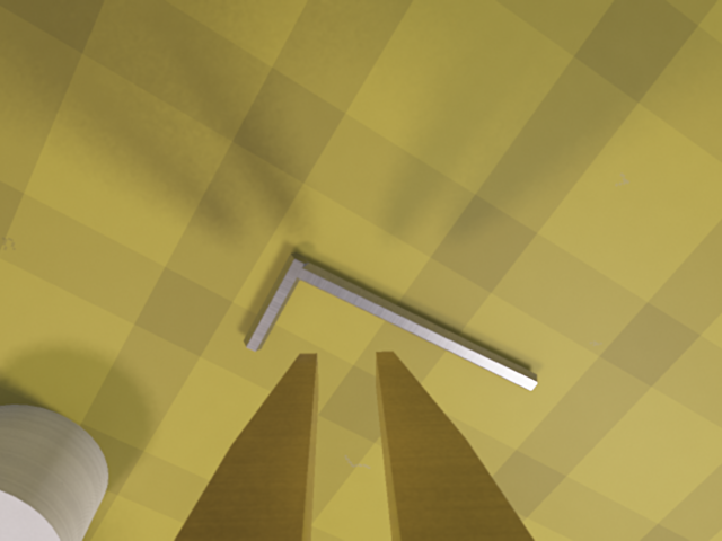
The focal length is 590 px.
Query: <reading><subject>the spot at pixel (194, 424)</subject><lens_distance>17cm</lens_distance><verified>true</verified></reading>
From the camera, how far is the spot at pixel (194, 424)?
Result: 17cm
